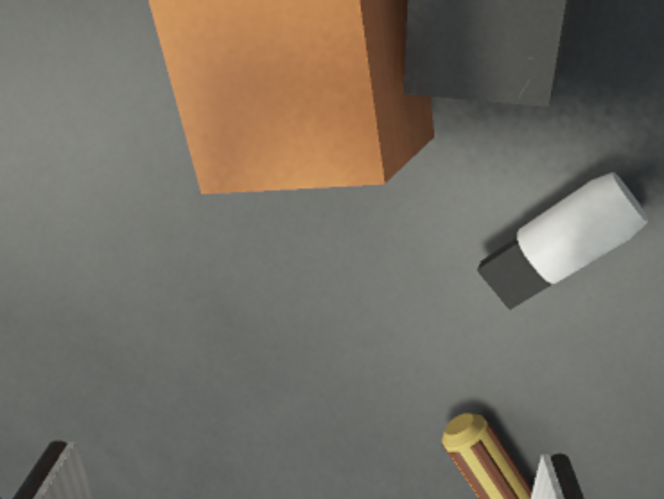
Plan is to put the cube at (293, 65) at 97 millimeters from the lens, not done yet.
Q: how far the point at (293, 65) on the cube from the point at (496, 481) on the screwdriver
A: Roughly 157 millimeters
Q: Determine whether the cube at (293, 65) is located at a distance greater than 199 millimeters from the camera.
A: No
